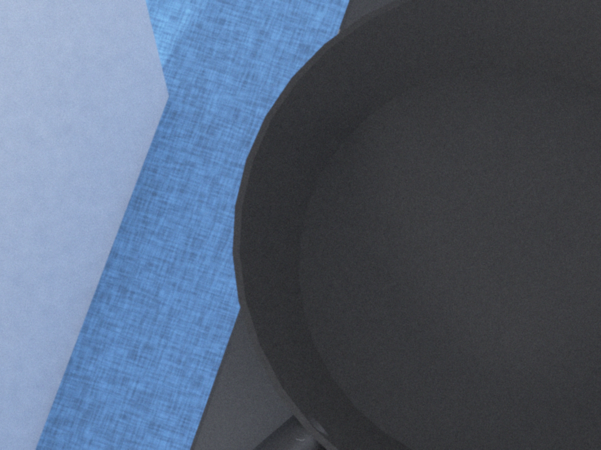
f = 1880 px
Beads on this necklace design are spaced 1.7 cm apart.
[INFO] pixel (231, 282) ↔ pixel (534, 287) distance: 82.4 cm
